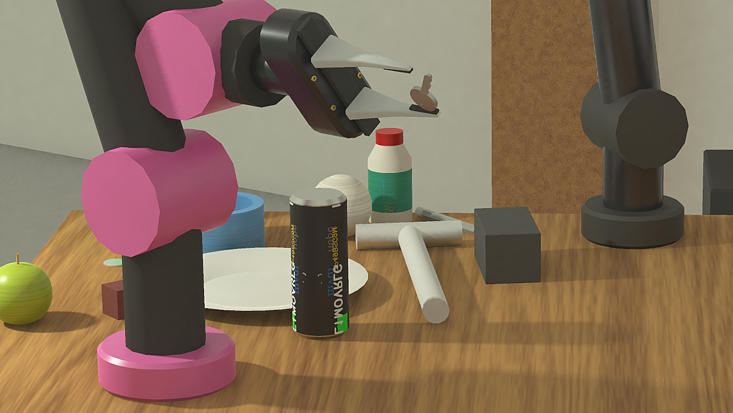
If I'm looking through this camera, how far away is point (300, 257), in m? 2.28 m
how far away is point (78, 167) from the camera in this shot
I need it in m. 6.71 m
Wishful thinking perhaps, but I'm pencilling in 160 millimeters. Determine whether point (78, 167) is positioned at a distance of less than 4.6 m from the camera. nope
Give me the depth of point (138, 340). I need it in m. 2.15 m
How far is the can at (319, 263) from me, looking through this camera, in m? 2.27 m
